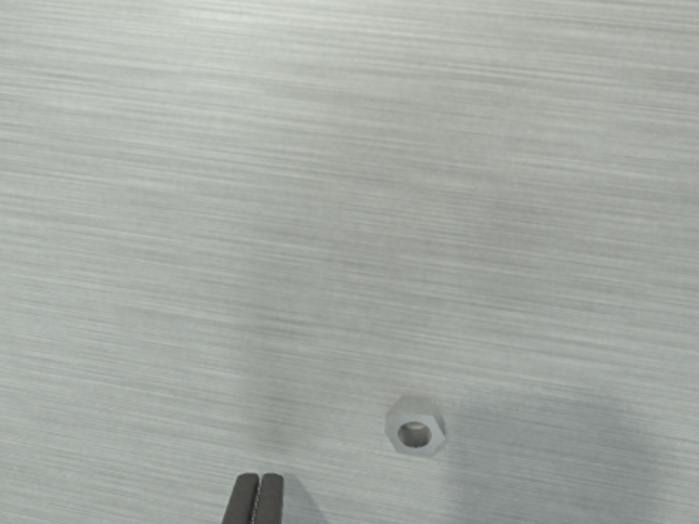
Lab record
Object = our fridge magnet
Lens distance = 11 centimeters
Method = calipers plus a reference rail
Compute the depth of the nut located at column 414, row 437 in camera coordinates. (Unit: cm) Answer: 12.9 cm
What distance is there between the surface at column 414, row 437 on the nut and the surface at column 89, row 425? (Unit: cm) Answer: 9.5 cm
